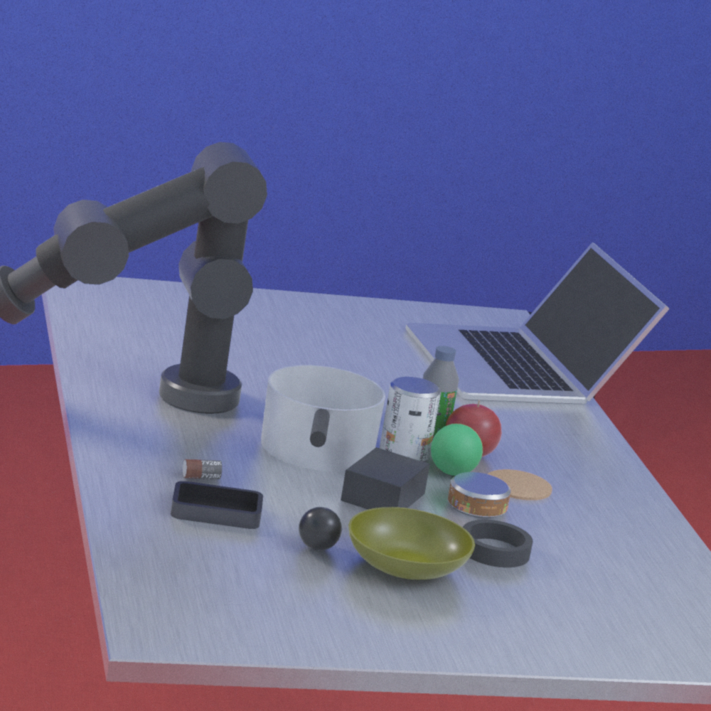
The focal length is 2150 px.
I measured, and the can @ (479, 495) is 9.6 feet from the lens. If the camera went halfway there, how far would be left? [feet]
4.8

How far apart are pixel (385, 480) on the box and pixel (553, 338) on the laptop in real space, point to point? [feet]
2.6

